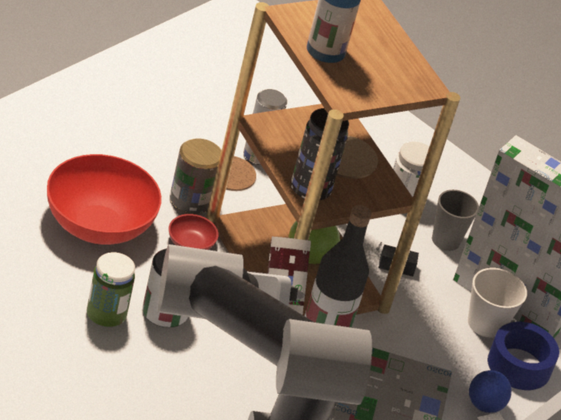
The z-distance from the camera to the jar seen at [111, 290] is 3.07 meters.
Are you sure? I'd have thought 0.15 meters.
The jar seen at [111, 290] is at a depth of 3.07 meters.
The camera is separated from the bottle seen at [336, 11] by 2.92 meters.
